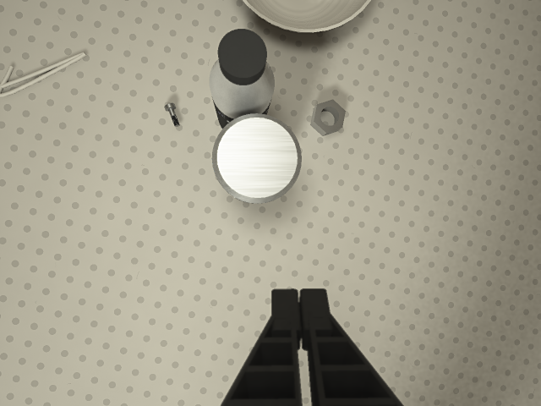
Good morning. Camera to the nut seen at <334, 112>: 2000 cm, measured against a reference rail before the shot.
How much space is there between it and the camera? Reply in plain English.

That 2000 cm doesn't fit this picture. I'd estimate 35.4 cm.

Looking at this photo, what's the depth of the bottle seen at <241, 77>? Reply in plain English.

Estimated at 19.7 cm.

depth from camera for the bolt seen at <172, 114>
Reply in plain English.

The depth is 33.8 cm.

